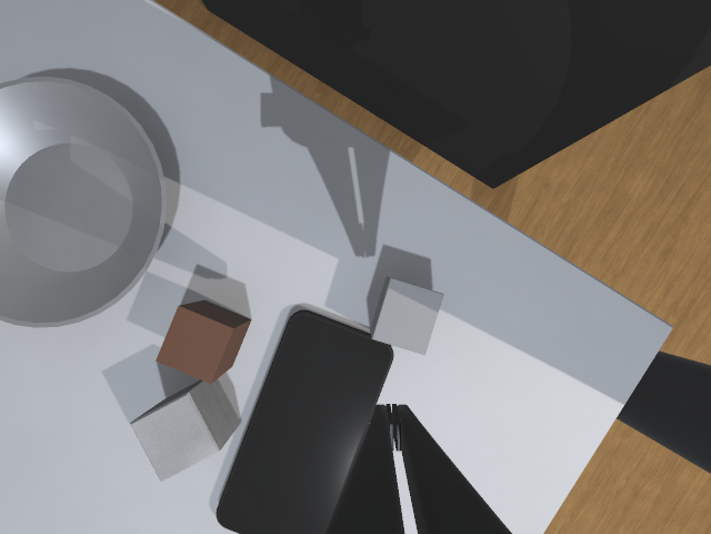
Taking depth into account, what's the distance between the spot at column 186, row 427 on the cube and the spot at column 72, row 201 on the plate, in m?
That's roughly 0.167 m.
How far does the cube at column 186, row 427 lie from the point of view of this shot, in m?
0.197 m from the camera.
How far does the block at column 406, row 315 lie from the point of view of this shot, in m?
Estimated at 0.204 m.
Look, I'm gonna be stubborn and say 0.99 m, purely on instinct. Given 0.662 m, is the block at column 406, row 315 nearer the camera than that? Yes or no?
yes
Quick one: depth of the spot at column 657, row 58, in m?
I'd say 0.412 m.
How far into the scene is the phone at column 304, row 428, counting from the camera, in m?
0.227 m from the camera.
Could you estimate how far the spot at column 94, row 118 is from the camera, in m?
Its depth is about 0.221 m.
